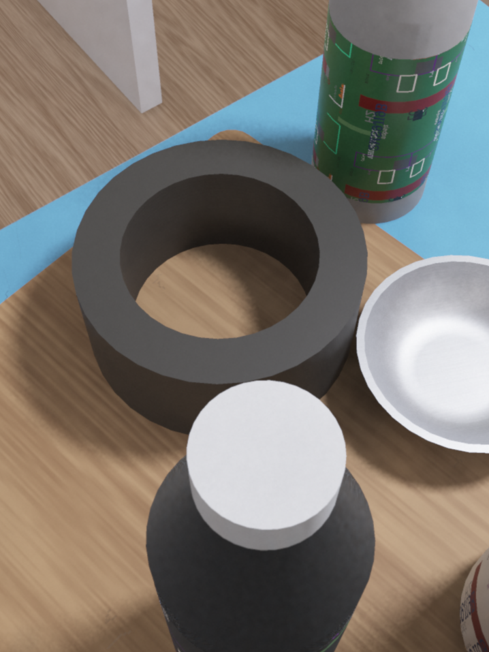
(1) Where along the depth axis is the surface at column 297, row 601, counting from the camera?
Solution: 7.4 inches from the camera.
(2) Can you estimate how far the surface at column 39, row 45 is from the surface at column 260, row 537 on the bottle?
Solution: About 70.1 inches, straight-line.
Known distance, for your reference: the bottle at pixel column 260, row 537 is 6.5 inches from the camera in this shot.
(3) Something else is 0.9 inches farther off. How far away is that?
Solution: That comes to 7.4 inches.
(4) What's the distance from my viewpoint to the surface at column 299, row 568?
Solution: 7.2 inches.
